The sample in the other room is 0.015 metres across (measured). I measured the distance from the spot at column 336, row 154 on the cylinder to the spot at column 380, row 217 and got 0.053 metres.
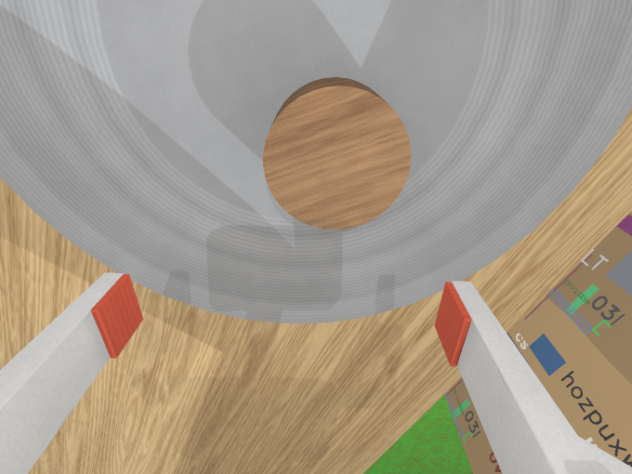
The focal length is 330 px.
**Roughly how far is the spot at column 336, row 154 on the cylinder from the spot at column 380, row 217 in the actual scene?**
0.053 metres.

